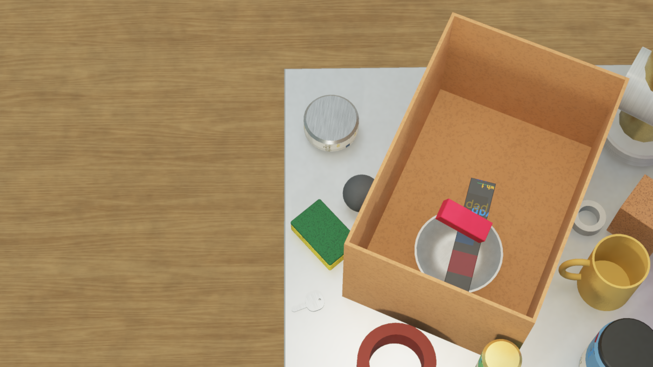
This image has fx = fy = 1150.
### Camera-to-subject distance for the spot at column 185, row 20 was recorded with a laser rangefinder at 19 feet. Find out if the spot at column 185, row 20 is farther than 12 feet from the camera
yes

